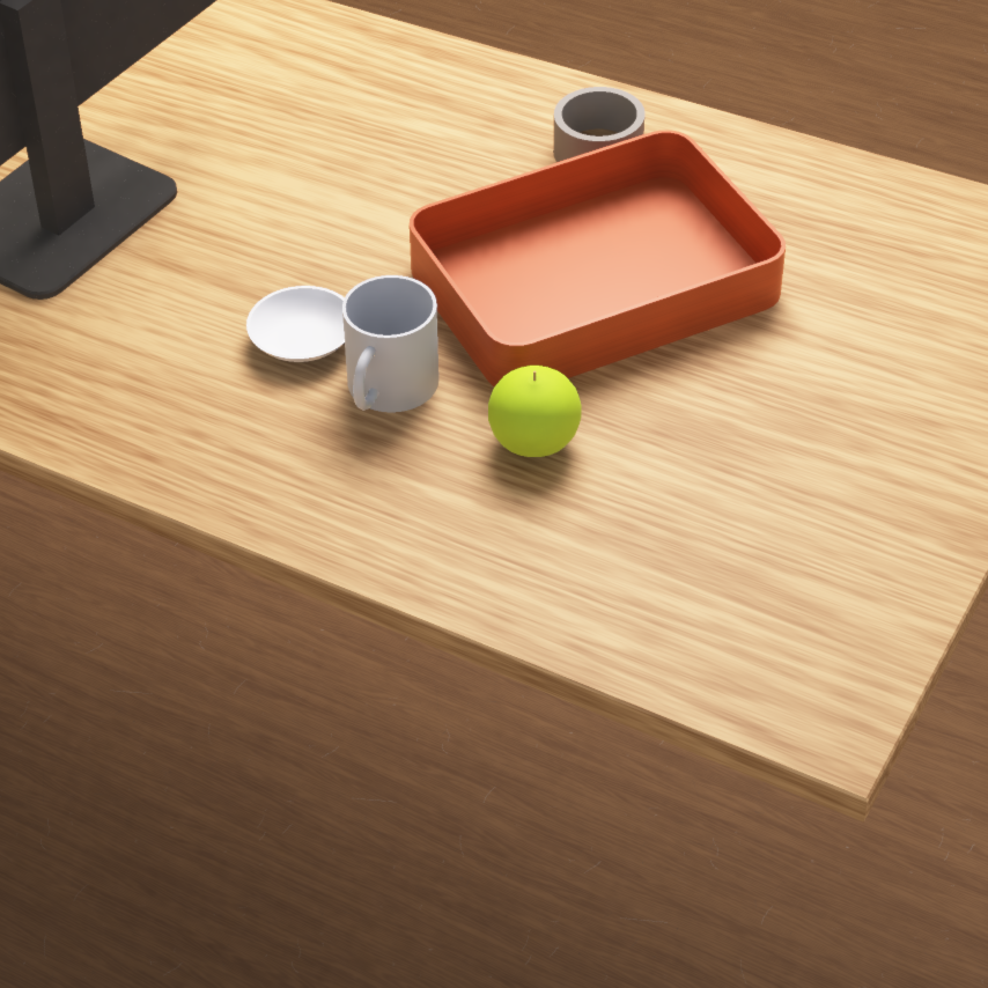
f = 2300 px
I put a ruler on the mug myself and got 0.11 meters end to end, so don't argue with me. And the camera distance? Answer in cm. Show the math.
Actual size ~ 11.0 cm (given)
Edge pixels: (388, 275), (393, 411)
Size in the image = sqrt((393 - 388)**2 + (411 - 275)**2) = 136 px
Depth = focal length * actual size / size in the image = 2300 * 11.0 / 136 = 186.0 cm
